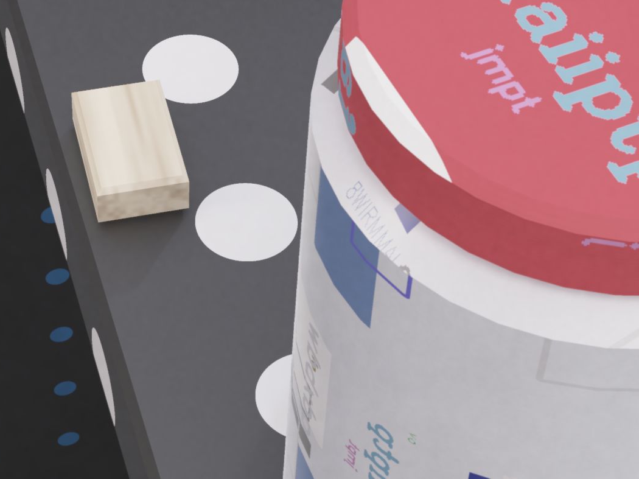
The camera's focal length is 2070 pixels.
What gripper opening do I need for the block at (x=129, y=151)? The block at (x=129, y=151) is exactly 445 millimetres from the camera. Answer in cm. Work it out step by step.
Distance from the camera = 44.5 cm (as stated)
Edges: (83, 161), (176, 138)
Apparent span = √((176 − 83)² + (161 − 138)²) = 96 px
Actual span = distance from the camera × apparent span / focal length = 44.5 × 96 / 2070 = 2.1 cm
